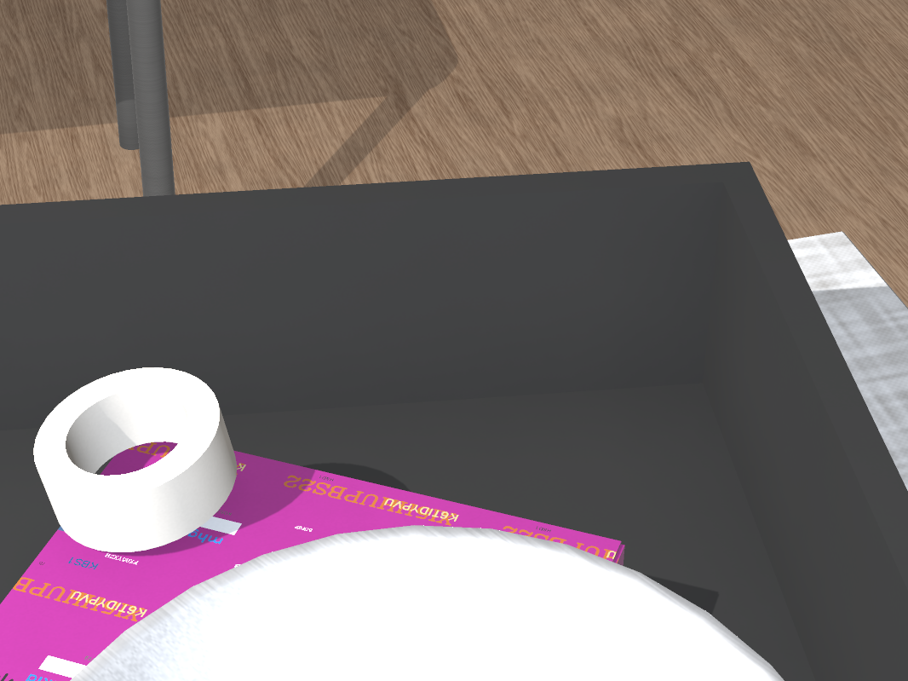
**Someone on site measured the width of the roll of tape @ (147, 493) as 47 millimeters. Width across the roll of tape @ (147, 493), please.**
47 millimeters

